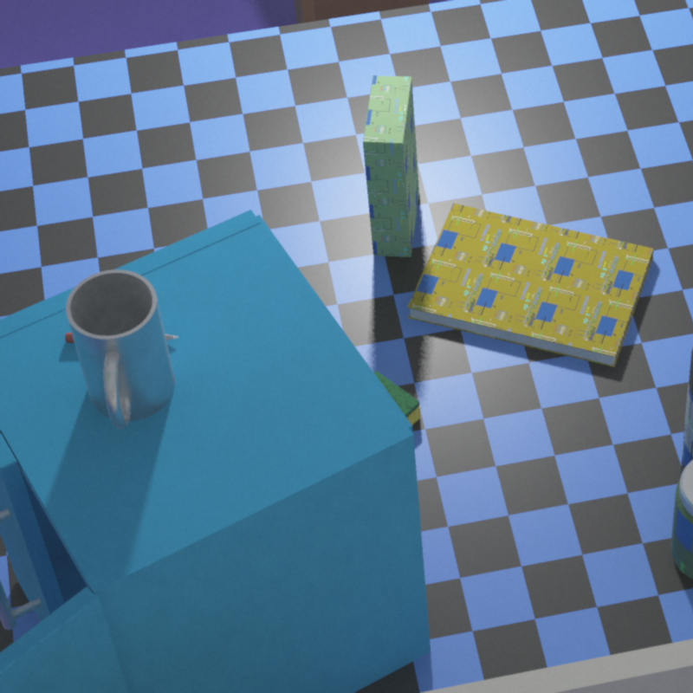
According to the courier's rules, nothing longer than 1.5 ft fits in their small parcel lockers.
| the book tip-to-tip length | 0.7 ft |
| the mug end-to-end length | 0.4 ft |
